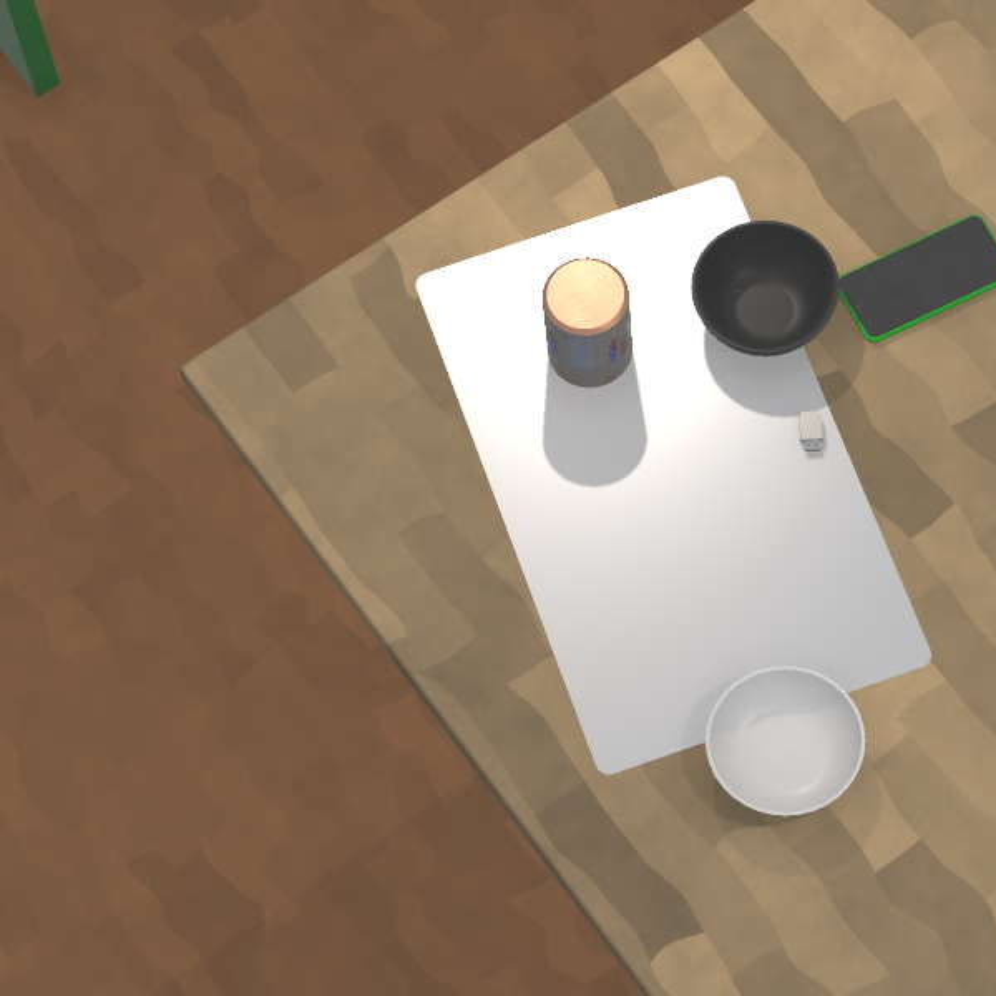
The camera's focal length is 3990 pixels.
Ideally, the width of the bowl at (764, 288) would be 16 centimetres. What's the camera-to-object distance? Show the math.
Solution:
Actual size ≈ 12.5 cm
Edges: (701, 256), (829, 320)
Size in pixels = √((829 − 701)² + (320 − 256)²) = 143 px
Distance from the camera = focal length × actual size / size in pixels = 3990 × 12.5 / 143 = 348.8 cm
